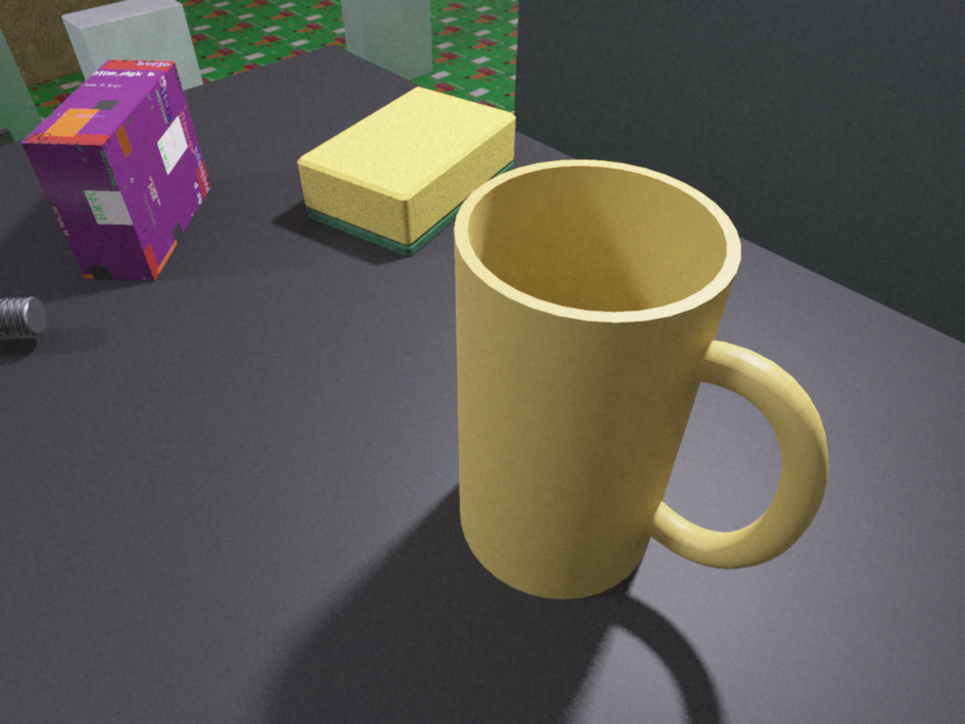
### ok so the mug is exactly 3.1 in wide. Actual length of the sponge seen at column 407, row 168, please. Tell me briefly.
4.6 in.

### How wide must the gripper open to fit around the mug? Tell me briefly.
According to the information above, 3.1 in.

